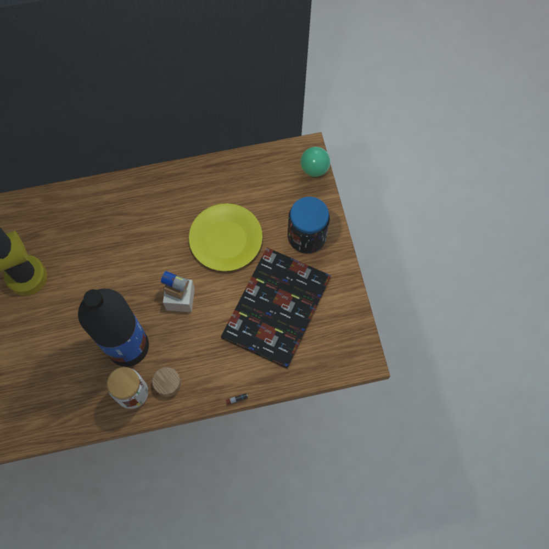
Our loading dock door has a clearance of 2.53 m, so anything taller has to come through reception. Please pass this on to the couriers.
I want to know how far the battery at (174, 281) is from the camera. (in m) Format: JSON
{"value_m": 1.4}
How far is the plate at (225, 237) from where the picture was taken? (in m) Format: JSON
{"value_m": 1.56}
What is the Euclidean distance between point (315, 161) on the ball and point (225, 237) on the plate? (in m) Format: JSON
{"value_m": 0.26}
